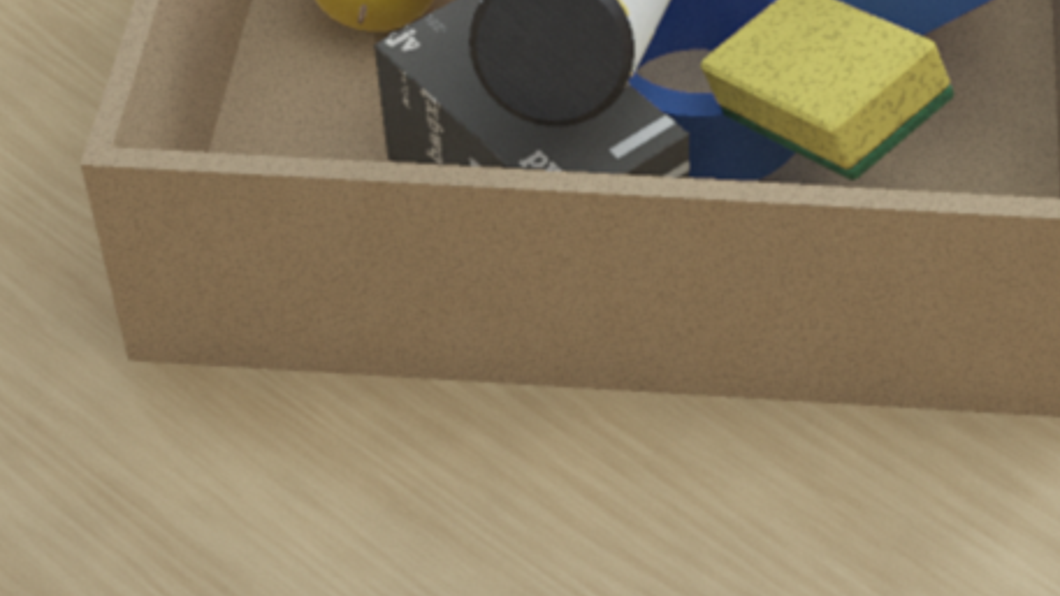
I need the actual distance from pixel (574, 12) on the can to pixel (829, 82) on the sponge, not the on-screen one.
4.5 in.
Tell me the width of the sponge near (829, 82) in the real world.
2.6 in.
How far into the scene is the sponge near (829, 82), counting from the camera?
40.5 in.
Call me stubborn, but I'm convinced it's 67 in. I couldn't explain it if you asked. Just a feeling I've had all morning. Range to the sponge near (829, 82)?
40.5 in.
